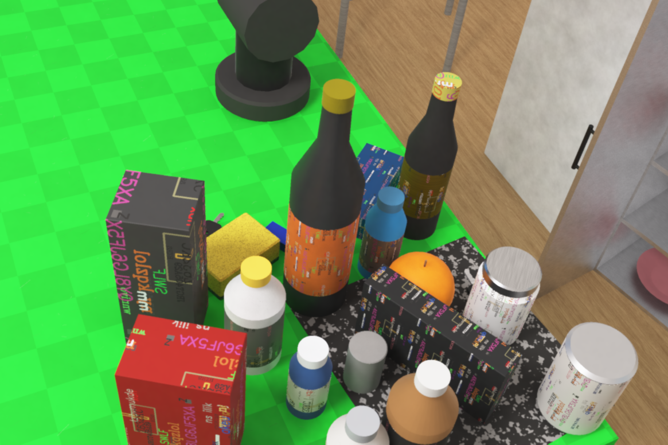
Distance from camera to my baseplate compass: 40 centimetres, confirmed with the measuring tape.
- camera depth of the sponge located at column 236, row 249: 93.3 centimetres
